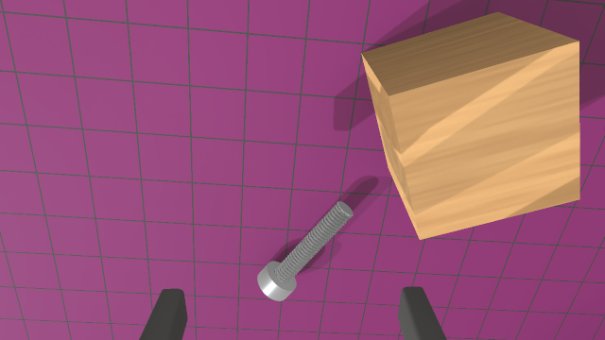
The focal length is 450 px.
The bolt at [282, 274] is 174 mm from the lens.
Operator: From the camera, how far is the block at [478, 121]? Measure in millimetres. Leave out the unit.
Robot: 110
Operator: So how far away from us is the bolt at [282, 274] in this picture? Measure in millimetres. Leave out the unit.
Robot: 174
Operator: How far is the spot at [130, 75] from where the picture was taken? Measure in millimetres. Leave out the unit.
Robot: 146
